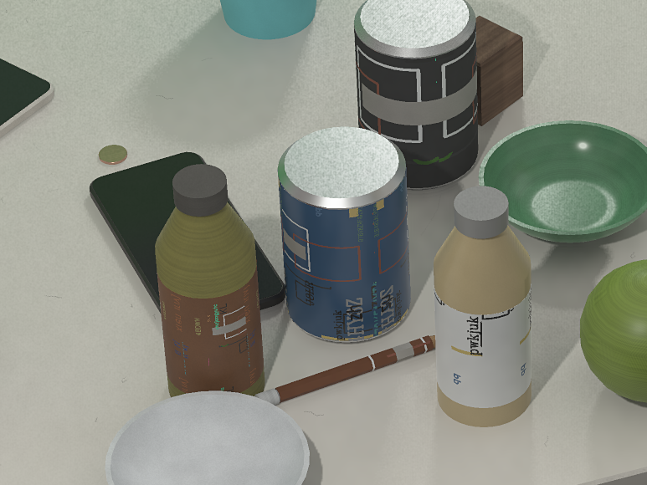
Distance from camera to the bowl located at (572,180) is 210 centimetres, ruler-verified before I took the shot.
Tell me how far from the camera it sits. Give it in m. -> 2.1 meters.
